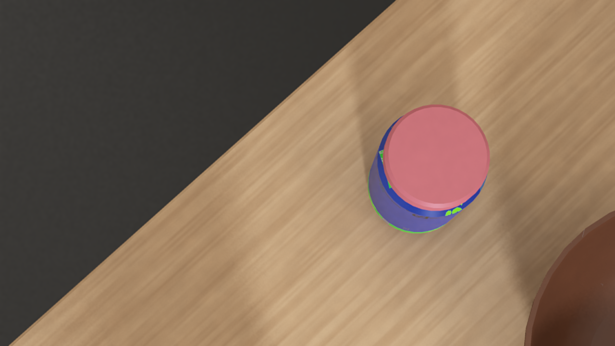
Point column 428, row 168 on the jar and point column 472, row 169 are 0.9 inches apart.
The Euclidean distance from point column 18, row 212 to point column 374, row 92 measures 30.6 inches.
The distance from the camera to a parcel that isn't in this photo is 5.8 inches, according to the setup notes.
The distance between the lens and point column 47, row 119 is 51.6 inches.
